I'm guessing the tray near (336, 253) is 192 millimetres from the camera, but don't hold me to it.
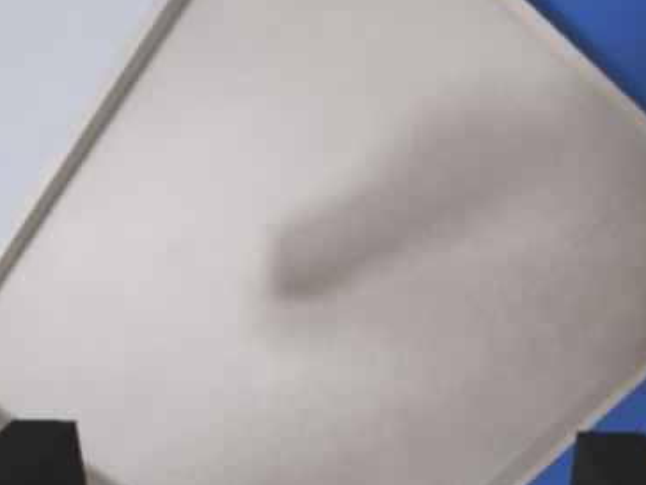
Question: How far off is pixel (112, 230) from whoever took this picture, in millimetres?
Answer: 171 millimetres

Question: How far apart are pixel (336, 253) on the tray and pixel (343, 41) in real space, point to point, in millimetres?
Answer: 64 millimetres

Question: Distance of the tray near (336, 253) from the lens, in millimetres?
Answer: 167 millimetres

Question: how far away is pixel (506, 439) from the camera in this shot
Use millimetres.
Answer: 182 millimetres

